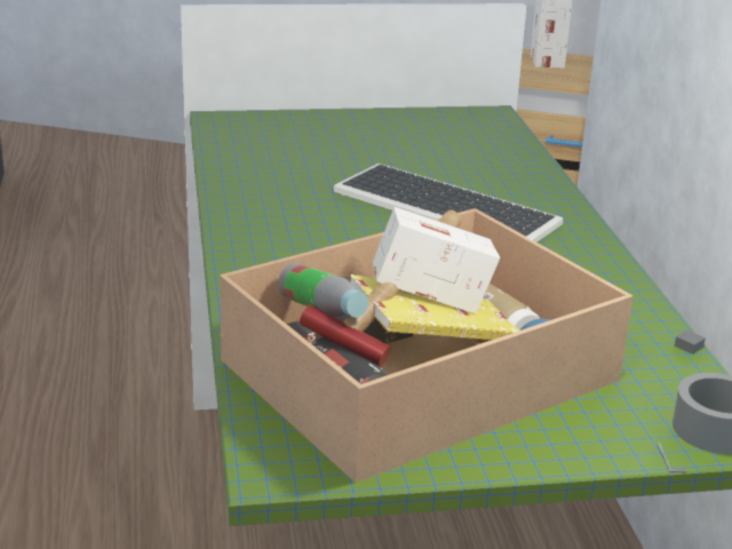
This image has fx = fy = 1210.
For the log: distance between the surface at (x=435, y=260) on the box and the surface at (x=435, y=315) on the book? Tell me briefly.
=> Looks like 0.07 metres.
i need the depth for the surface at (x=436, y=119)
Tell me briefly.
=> That's 2.35 metres.
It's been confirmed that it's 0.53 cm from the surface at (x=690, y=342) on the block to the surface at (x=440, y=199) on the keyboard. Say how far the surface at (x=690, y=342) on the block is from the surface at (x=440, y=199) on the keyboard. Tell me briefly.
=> I think there's been a mix-up: it looks like 0.53 metres, not 0.53 cm.
